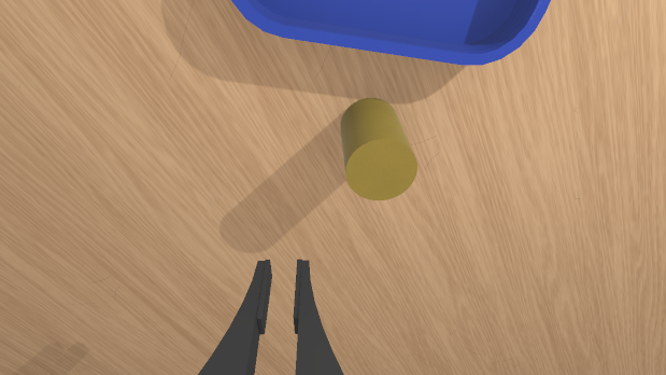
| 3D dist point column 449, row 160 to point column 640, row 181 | 12.9 centimeters |
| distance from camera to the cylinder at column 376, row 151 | 17.3 centimeters |
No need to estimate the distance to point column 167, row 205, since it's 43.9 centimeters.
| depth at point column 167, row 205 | 43.9 centimeters |
